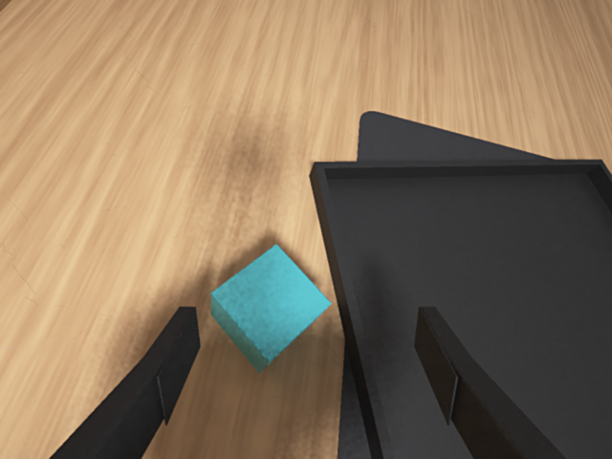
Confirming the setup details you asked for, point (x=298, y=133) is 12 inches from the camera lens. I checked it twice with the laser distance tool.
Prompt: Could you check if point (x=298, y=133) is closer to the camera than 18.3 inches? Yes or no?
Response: Yes

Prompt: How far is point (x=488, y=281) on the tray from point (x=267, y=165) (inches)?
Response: 7.4 inches

